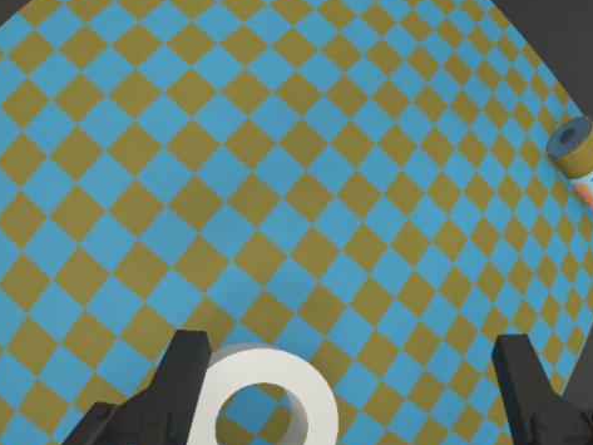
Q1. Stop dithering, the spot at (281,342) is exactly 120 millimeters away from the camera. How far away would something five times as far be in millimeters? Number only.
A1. 600

